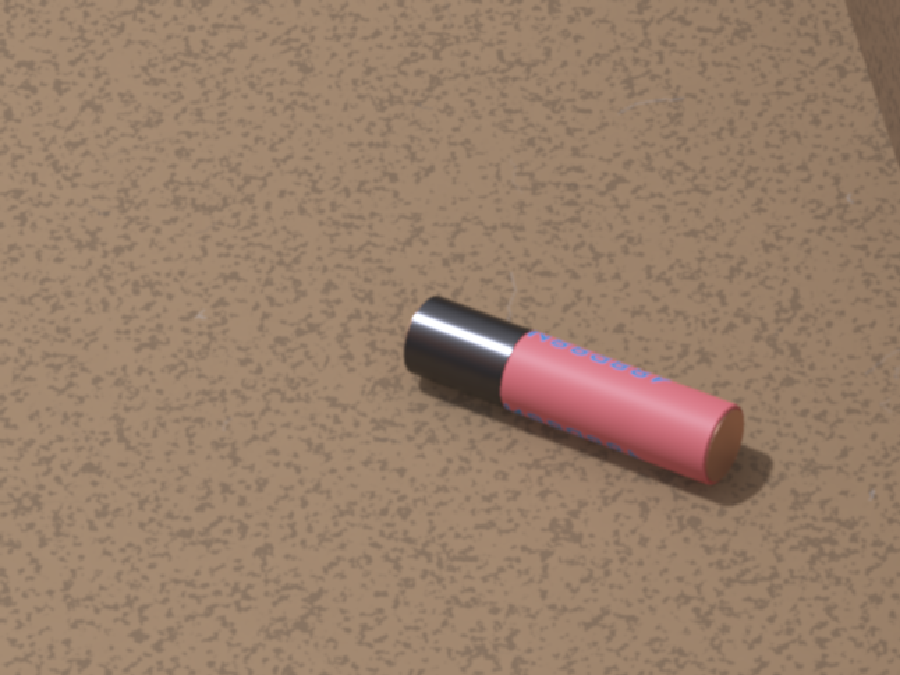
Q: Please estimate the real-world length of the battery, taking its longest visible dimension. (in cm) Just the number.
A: 4.5
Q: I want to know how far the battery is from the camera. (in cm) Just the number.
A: 69.8
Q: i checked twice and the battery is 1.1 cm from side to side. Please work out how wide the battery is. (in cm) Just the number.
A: 1.1
